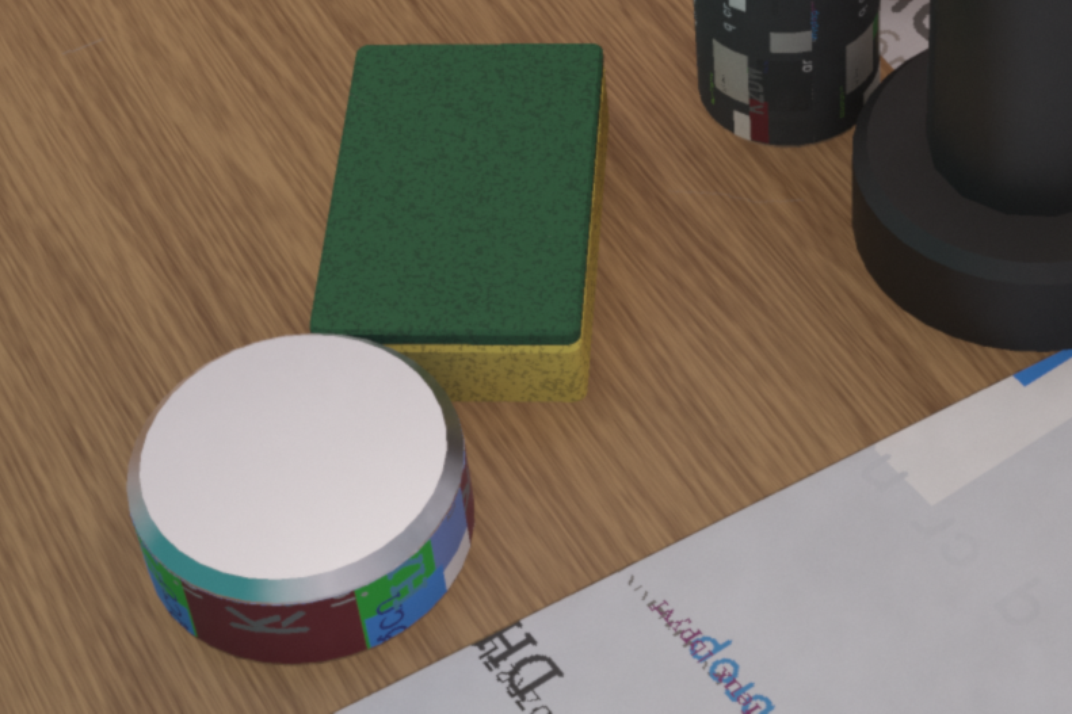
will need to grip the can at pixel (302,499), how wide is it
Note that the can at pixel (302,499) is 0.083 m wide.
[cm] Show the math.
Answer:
True size = 8.3 cm, as given
No estimate is needed, so the answer is 8.3 cm.
